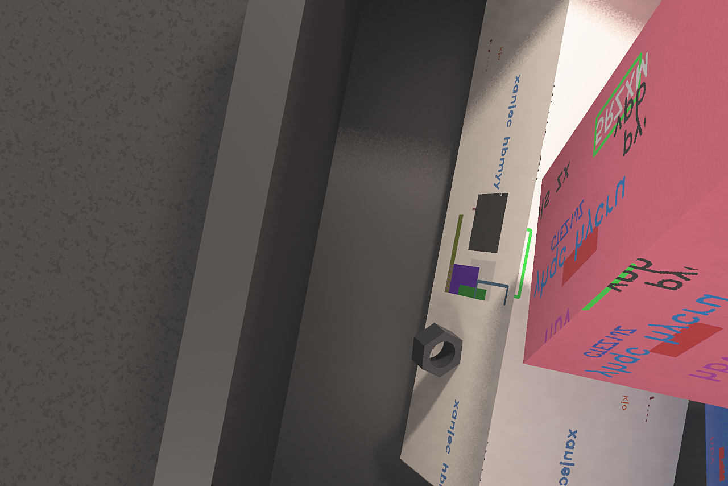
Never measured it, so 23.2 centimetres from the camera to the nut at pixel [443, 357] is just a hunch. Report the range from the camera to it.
30.5 centimetres
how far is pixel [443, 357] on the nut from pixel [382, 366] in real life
6.5 centimetres
